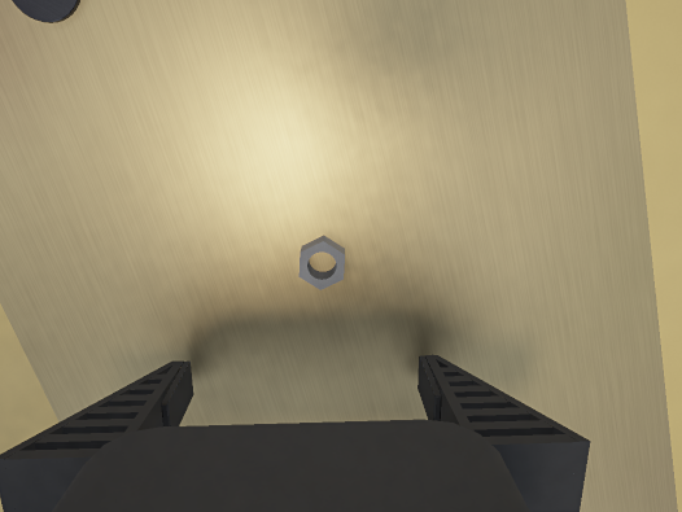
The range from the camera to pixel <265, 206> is 0.167 m.
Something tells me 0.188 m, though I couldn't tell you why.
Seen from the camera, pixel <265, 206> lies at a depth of 0.167 m.
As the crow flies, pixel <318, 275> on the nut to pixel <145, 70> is 0.092 m.
